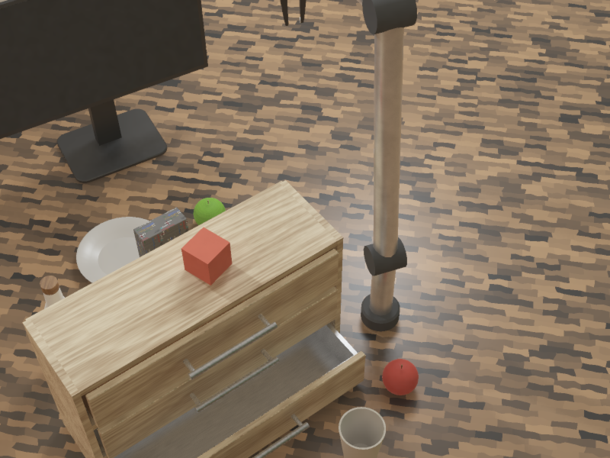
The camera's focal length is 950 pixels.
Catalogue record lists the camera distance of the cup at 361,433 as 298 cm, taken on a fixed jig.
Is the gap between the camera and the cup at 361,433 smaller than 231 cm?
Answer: No
